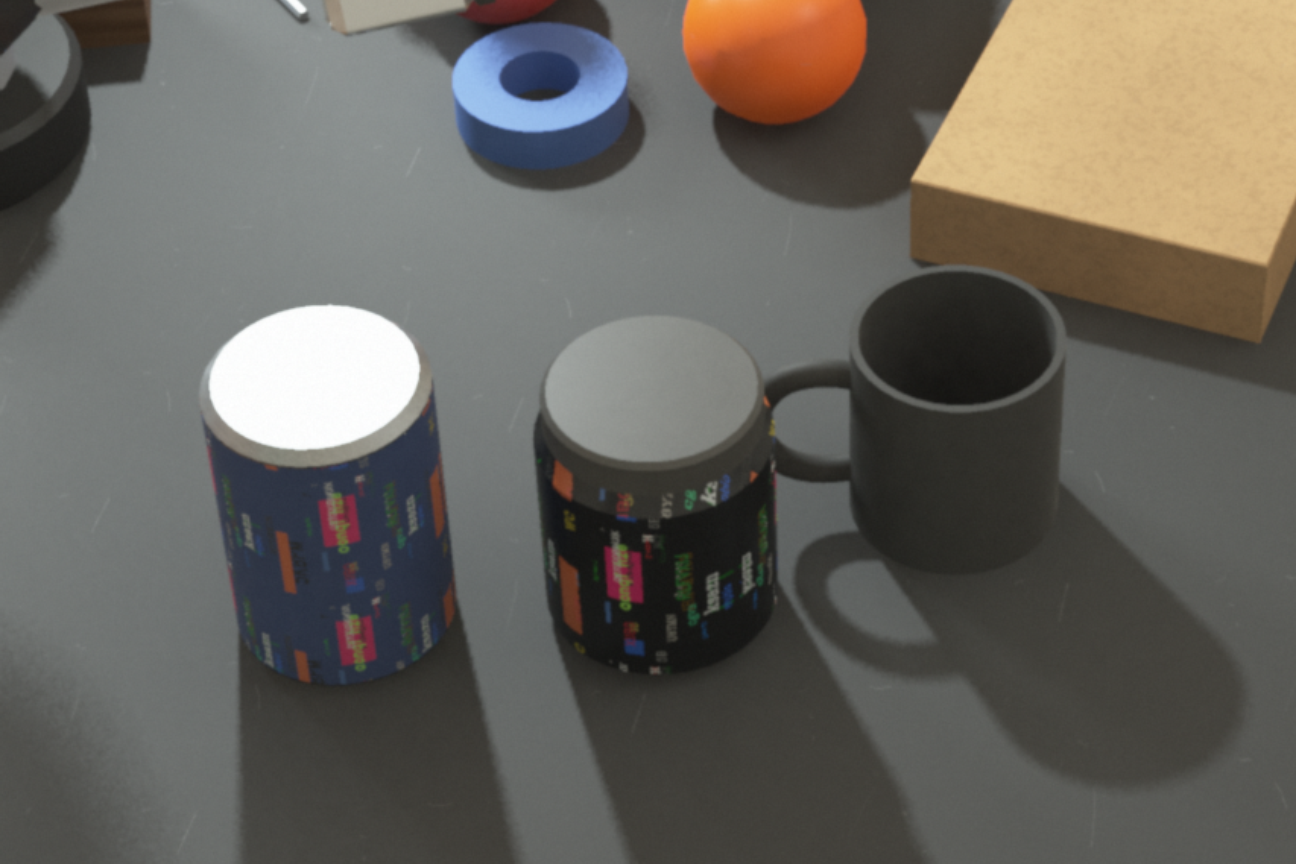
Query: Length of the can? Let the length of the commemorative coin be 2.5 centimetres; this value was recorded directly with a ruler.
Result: Around 12.6 centimetres long.
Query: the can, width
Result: 7.2 centimetres
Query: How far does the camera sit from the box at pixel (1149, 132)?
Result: It's 130.2 centimetres away.
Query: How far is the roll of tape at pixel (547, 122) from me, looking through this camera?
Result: Roughly 134.3 centimetres from the viewpoint.
